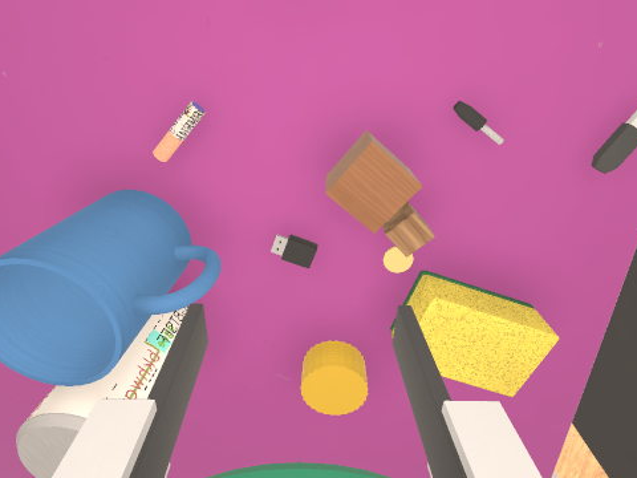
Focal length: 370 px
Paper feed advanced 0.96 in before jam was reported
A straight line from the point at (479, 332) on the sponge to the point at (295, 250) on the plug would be 5.4 in long.
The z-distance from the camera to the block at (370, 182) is 8.4 in.
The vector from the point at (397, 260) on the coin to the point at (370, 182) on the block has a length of 3.3 in.
